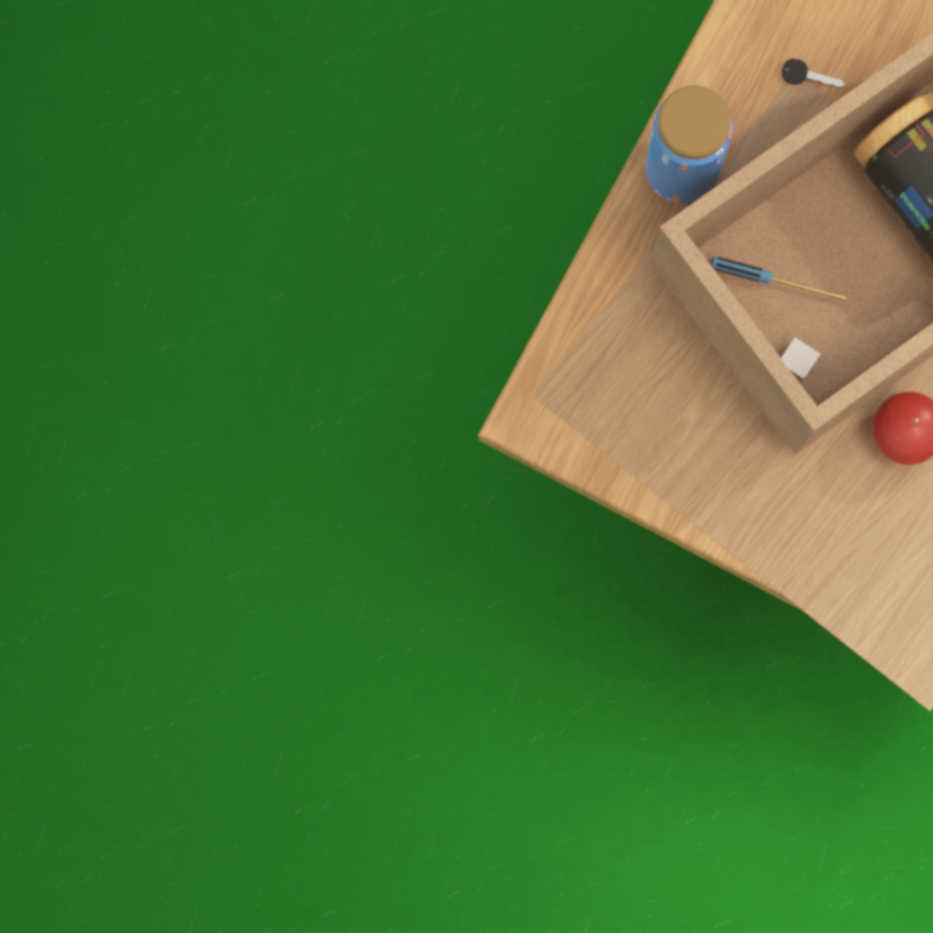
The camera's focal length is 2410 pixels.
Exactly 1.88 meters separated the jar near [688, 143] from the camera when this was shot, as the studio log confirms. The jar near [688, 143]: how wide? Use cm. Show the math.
Distance from the camera = 188.0 cm (your figure)
Opposite edges: (651, 135), (725, 153)
Span in the image = √((725 − 651)² + (153 − 135)²) = 76 px
Actual span = distance from the camera × span in the image / focal length = 188.0 × 76 / 2410 = 5.9 cm
